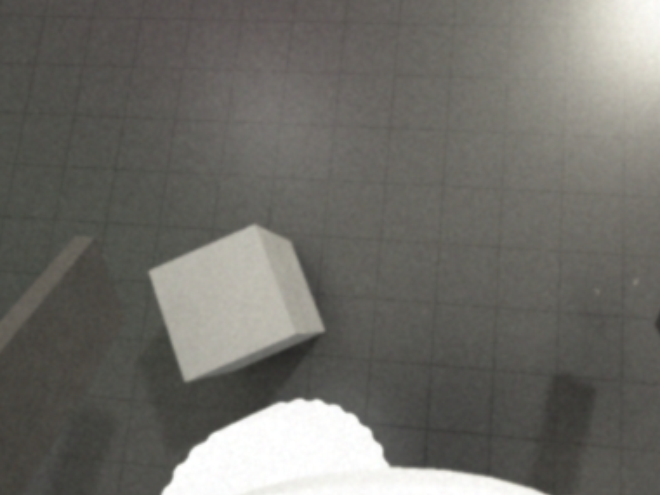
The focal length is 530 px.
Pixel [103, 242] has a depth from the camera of 15.6 centimetres.
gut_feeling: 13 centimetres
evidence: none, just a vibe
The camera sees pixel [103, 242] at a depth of 15.6 centimetres.
